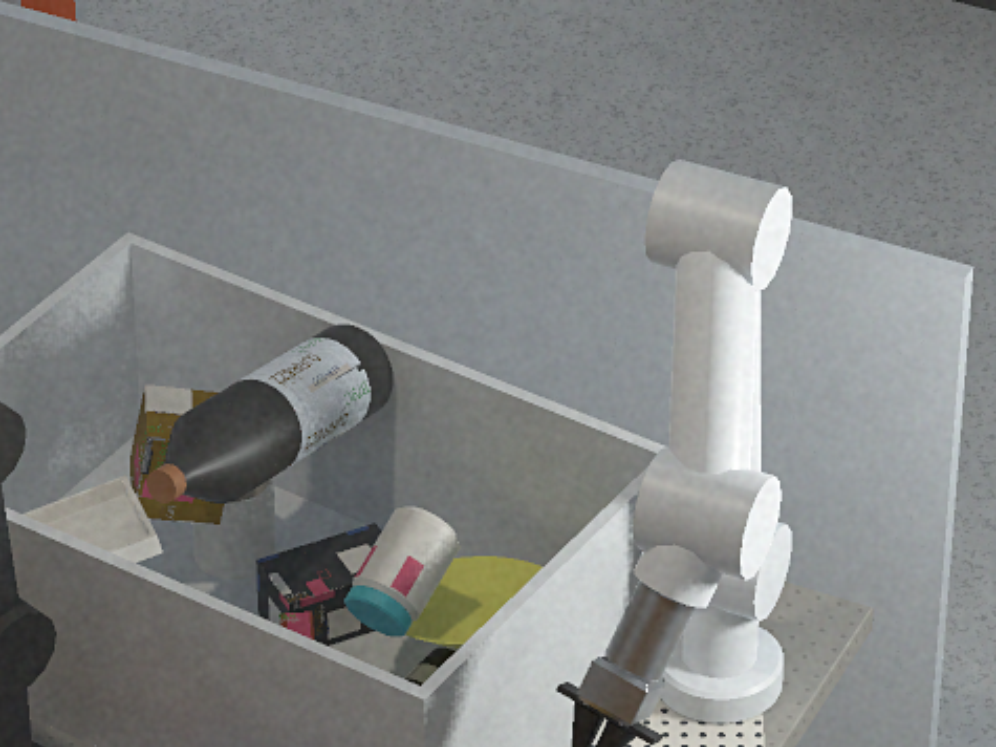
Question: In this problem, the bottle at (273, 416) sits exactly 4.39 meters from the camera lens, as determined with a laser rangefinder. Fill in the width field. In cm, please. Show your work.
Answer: Distance ≈ 439.0 cm (your figure)
Edges: (241, 379), (293, 465)
Apparent span = sqrt((293 - 241)^2 + (465 - 379)^2) = 100 px
Focal length ≈ 5020 px
True span = distance * apparent span / focal length = 439.0 * 100 / 5020 = 8.7 cm
